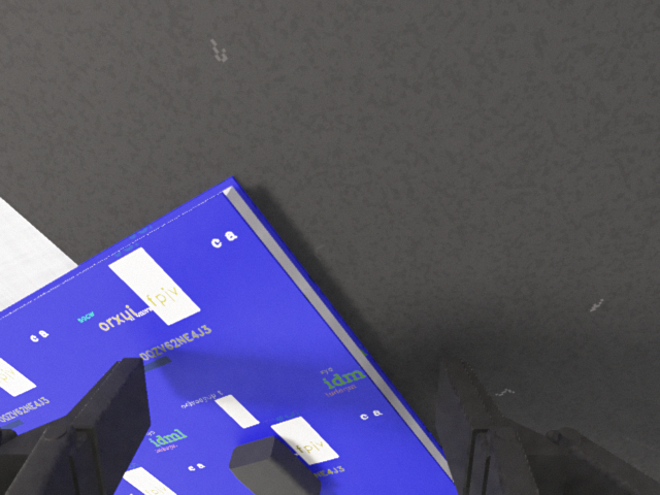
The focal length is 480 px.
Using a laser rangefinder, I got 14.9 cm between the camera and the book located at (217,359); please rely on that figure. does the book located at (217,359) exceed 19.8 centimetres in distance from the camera No.
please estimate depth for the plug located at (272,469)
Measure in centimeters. About 16.2 centimetres.
